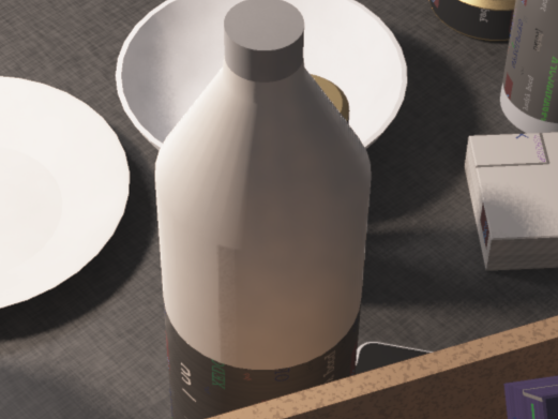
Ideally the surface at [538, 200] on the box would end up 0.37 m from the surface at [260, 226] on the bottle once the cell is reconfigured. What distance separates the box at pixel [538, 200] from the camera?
0.901 m
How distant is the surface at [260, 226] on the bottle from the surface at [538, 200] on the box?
0.339 m
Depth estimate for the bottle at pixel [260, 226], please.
0.601 m
